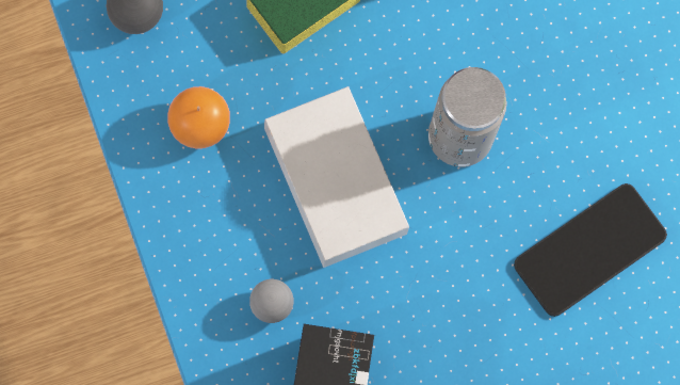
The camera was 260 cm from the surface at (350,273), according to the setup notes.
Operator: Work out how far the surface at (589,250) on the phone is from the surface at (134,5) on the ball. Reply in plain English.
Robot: From the surface at (589,250) on the phone to the surface at (134,5) on the ball it is 51 cm.
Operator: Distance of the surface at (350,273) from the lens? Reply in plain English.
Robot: The range from the camera to the surface at (350,273) is 260 cm.
